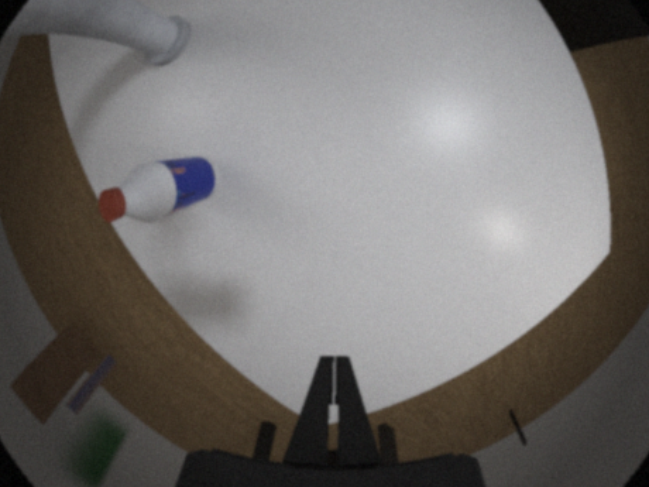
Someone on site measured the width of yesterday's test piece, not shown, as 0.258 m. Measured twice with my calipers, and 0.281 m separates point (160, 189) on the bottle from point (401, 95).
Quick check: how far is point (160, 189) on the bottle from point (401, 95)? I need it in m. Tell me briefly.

Straight line: 0.281 m.

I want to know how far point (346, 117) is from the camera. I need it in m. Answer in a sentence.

It's 0.255 m away.

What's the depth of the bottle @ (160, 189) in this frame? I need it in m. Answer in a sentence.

That's 0.176 m.

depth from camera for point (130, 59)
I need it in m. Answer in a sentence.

It's 0.217 m away.

